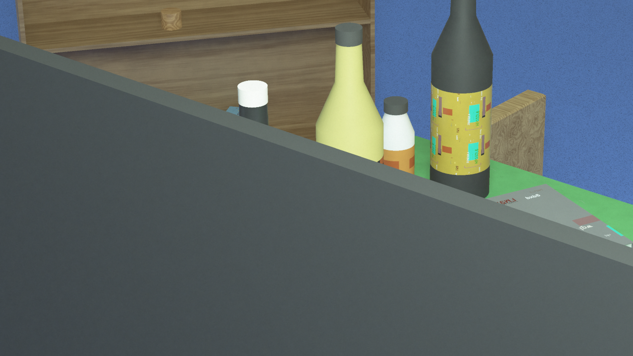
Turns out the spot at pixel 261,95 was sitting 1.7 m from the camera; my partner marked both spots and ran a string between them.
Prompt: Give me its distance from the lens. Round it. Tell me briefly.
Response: The spot at pixel 261,95 sits 1.7 m from the camera.

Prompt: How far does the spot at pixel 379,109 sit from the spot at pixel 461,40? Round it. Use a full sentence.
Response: The Euclidean distance from the spot at pixel 461,40 to the spot at pixel 379,109 measures 2 m.

